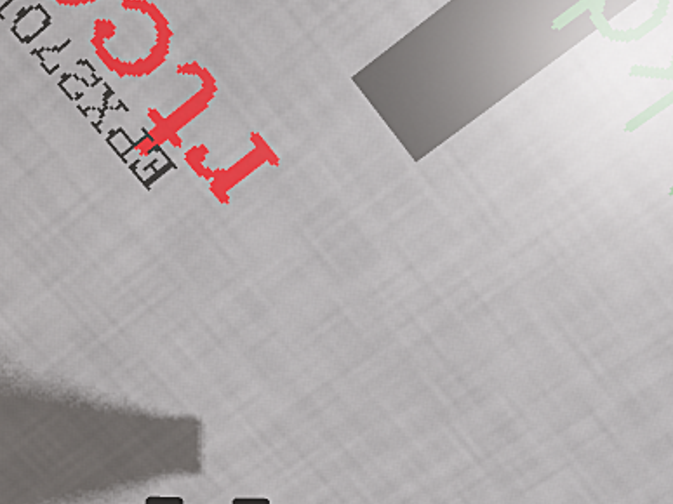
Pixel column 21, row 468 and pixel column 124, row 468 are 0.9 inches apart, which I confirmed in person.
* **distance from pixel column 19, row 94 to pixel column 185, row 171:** 1.4 inches
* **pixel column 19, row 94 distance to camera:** 6.9 inches
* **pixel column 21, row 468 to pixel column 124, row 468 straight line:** 0.9 inches
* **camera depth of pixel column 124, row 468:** 8 inches
